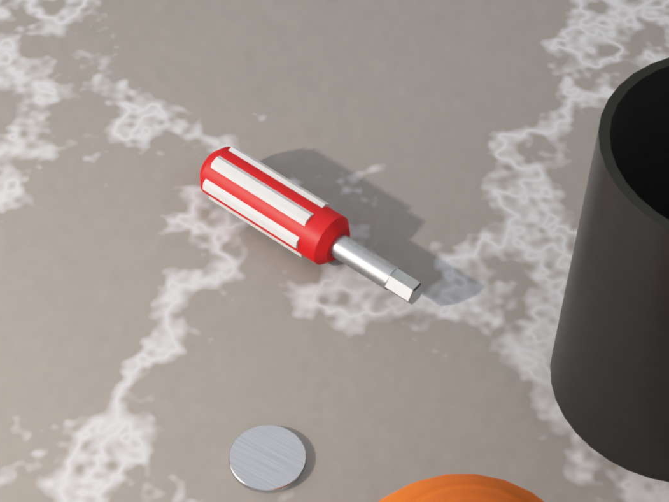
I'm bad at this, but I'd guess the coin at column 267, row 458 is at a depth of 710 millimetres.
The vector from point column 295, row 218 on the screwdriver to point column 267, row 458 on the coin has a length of 86 millimetres.
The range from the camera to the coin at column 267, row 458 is 482 millimetres.
